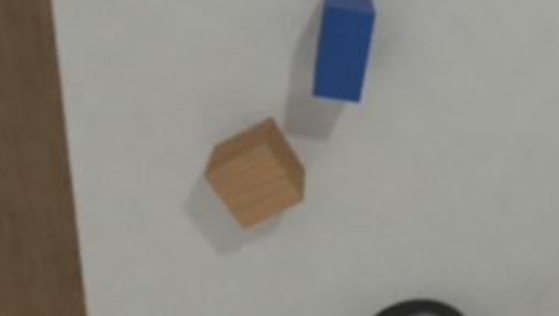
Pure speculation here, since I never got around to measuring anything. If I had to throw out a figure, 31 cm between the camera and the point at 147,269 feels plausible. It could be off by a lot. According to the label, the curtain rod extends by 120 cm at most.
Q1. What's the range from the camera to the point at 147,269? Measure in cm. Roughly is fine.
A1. Maybe 47 cm.

